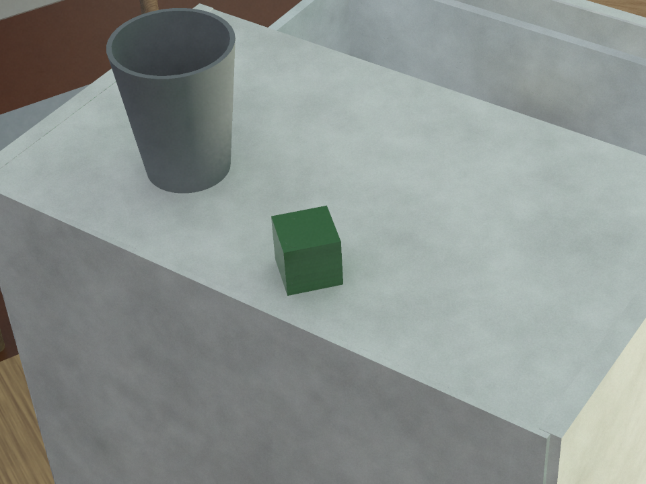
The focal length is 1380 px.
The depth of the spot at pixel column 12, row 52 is 320.9 centimetres.
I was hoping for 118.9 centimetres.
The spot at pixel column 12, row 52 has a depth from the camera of 320.9 centimetres.
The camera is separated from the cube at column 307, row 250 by 73.5 centimetres.
